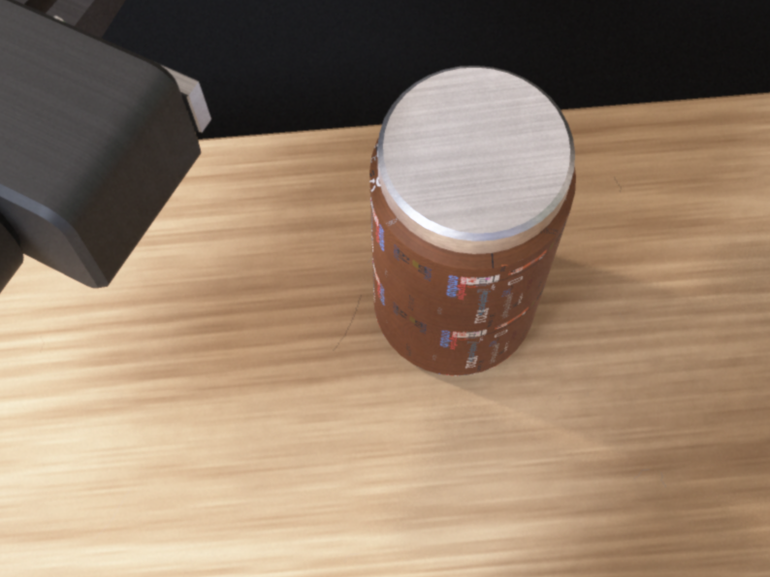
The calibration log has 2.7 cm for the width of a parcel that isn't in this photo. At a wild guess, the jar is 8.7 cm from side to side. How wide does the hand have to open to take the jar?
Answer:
7.1 cm
